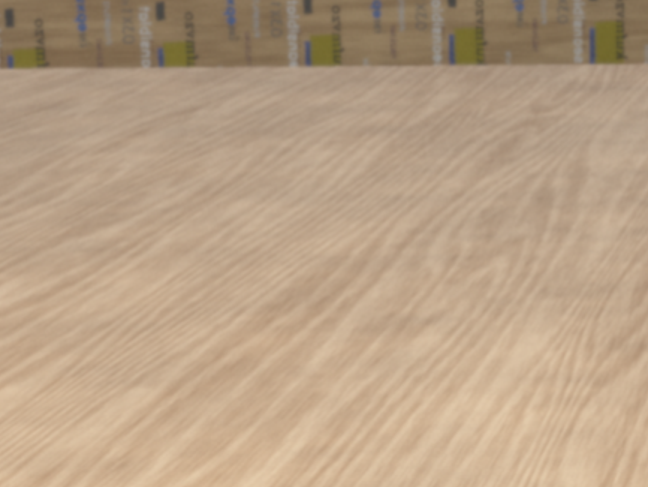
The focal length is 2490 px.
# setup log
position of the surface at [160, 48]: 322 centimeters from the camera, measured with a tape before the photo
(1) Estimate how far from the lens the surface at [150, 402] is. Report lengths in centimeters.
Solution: Depth: 70 centimeters.
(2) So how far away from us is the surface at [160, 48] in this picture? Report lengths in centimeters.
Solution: That's 322 centimeters.
